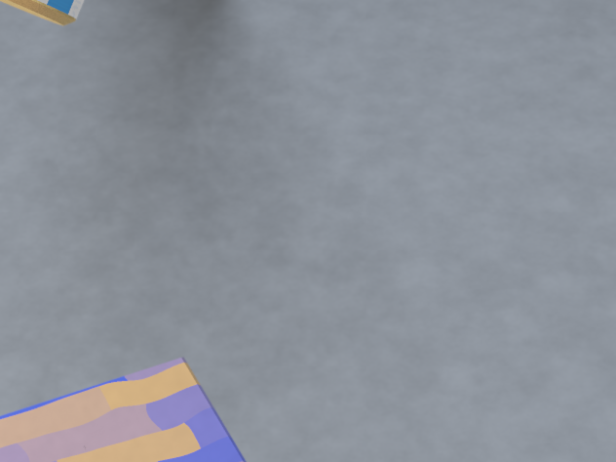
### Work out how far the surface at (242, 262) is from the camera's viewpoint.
2.46 m

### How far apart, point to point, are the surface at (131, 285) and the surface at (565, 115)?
0.69 m

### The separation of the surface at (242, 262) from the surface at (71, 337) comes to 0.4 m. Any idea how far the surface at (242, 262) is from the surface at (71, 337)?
0.4 m

